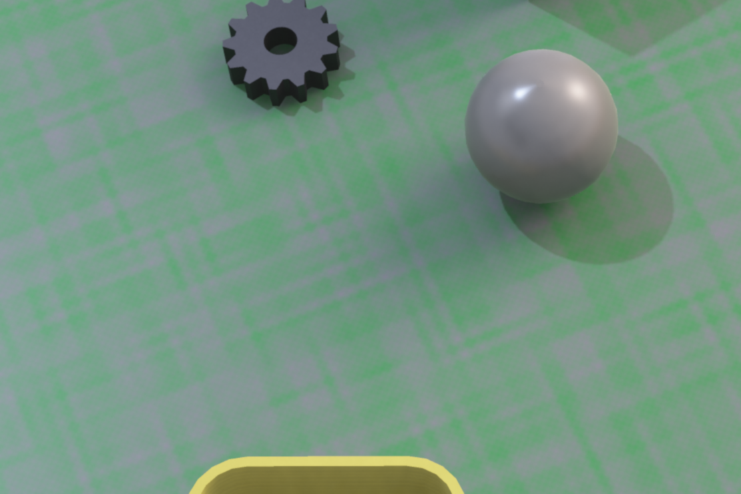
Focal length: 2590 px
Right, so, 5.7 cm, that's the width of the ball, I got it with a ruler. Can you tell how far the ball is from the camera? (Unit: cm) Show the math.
Actual size ≈ 5.7 cm (from the question)
Edges: (464, 126), (617, 126)
Size in the image = 617 - 464 = 153 px
Distance from the camera = focal length * actual size / size in the image = 2590 * 5.7 / 153 = 96.5 cm
